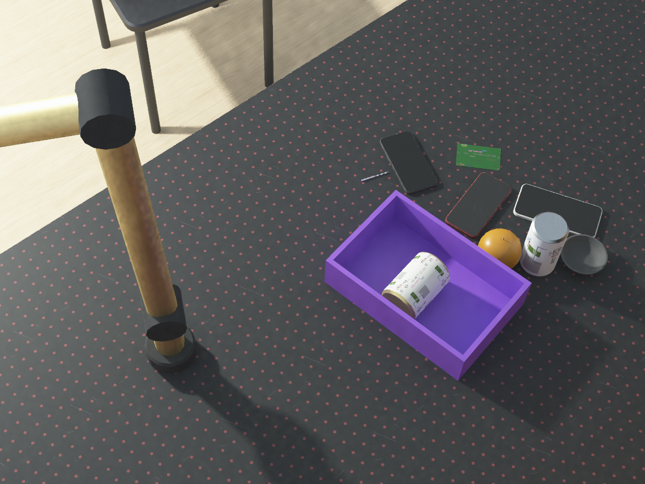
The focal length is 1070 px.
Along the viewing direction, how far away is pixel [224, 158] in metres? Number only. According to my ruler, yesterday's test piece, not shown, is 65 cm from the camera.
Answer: 2.07
